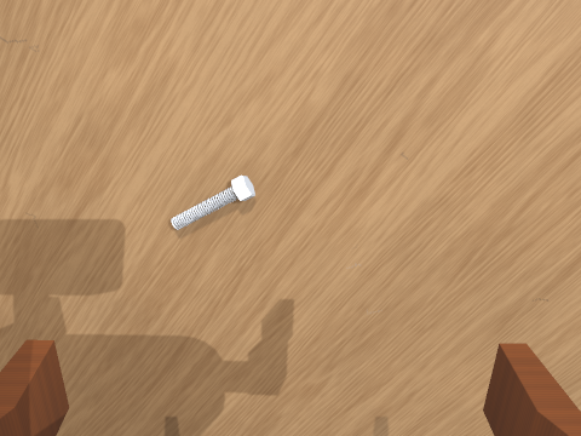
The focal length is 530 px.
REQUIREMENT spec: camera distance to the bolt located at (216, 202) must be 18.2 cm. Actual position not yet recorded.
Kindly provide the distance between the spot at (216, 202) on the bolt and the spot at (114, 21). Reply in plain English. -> It's about 7.9 cm.
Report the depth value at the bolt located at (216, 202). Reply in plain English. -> 21.9 cm.
